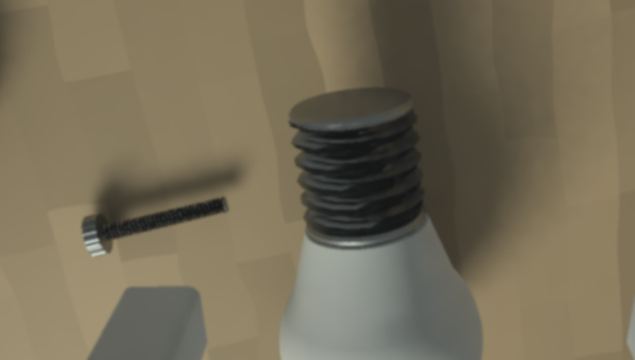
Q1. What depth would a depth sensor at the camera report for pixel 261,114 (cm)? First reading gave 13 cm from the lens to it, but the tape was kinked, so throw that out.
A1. 17

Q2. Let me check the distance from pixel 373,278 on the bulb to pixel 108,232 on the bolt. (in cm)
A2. 7

